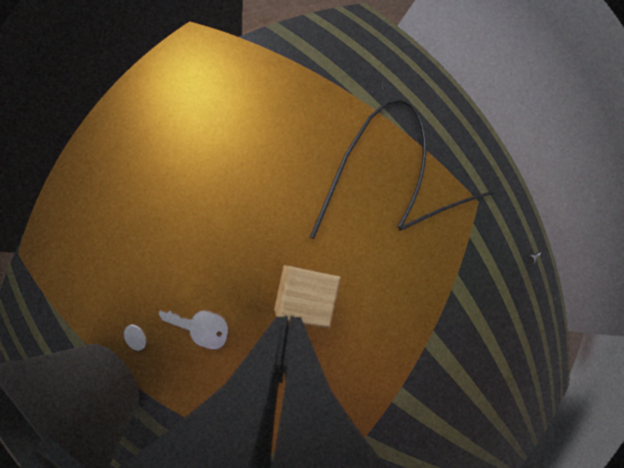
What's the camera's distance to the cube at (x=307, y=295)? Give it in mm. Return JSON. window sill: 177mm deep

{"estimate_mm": 115}

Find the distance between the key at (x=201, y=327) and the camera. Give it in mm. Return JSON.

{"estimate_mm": 123}

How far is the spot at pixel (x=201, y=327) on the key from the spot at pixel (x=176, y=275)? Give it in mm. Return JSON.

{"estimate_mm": 35}

